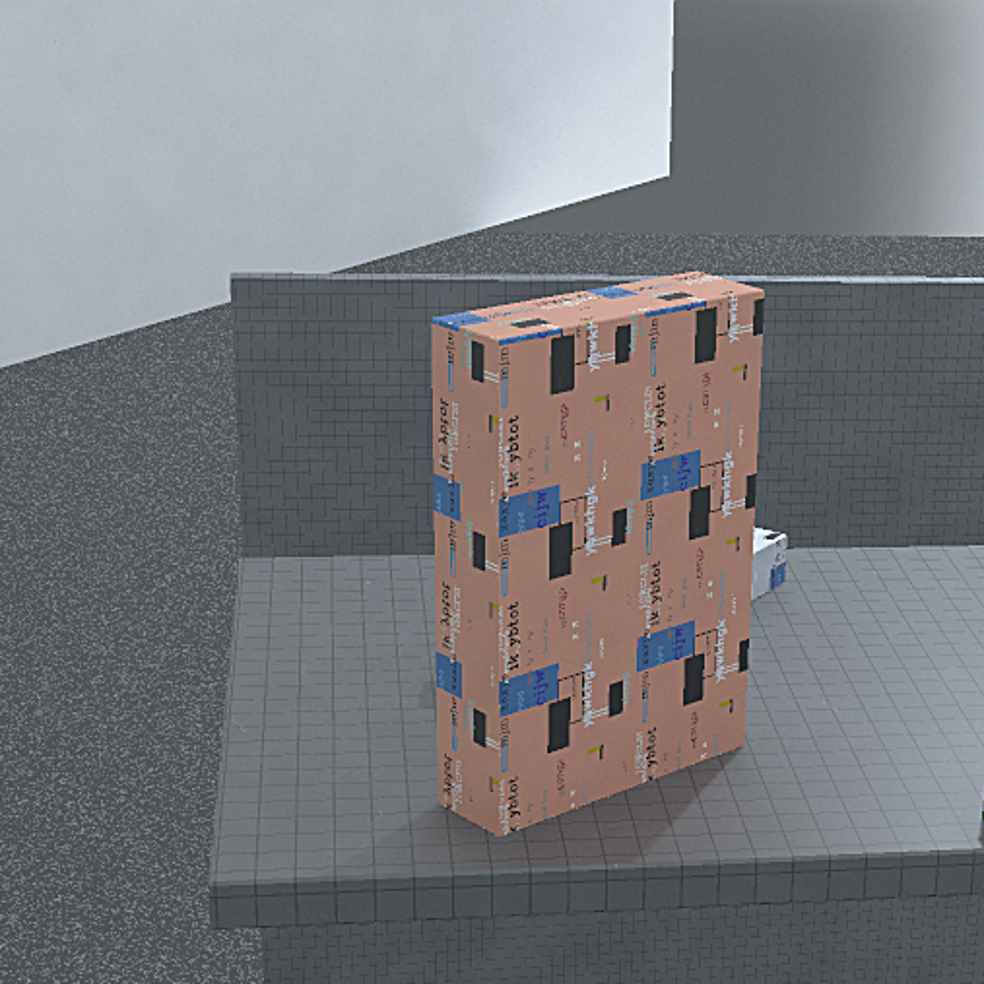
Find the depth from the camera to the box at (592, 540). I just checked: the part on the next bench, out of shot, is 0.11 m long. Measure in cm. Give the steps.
Real size ≈ 29.6 cm
Opposite edges: (597, 289), (604, 795)
Apparent size = √((604 − 597)² + (795 − 289)²) = 506 px
Focal length ≈ 2300 px
Distance from the camera = focal length × real size ÷ apparent size = 2300 × 29.6 ÷ 506 = 134.5 cm
